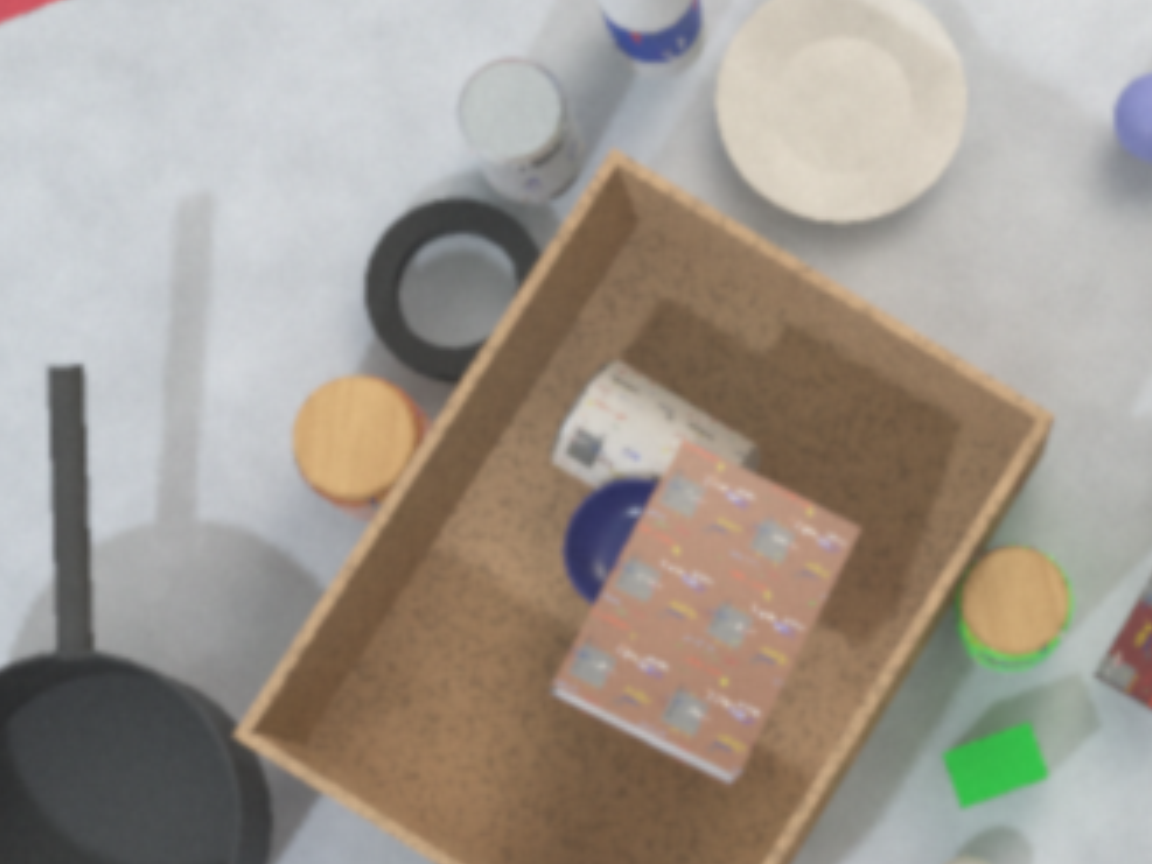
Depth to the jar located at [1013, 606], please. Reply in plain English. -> Roughly 6.4 feet from the viewpoint.
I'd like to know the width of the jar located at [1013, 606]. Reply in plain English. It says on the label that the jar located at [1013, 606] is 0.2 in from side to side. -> 0.2 in can't be right. It looks like about 0.2 feet.
